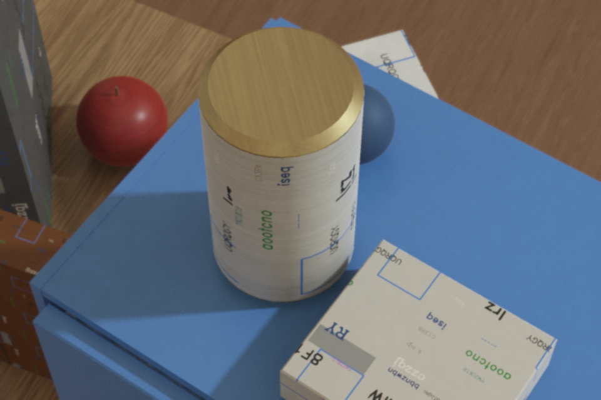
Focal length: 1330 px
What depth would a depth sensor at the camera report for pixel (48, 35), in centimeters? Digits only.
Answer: 123.7
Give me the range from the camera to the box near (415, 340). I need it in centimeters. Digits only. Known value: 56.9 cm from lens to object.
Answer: 56.9
